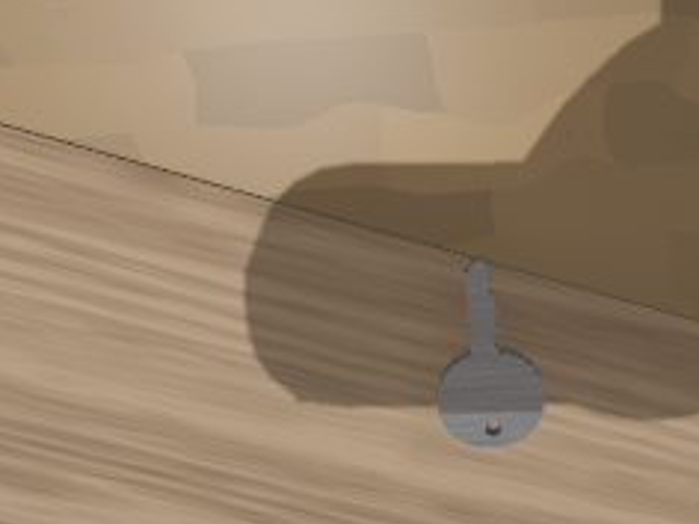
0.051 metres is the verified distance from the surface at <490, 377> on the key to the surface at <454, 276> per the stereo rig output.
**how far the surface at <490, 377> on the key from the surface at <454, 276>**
0.051 metres

